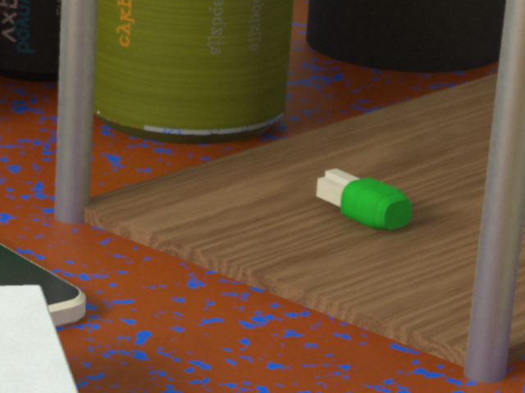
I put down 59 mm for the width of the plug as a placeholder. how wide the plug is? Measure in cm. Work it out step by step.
Distance ≈ 78.2 cm
Edge pixels: (354, 220), (372, 178)
Apparent size = √((372 − 354)² + (220 − 178)²) = 46 px
Focal length ≈ 2270 px
Real size = distance × apparent size ÷ focal length = 78.2 × 46 ÷ 2270 = 1.6 cm
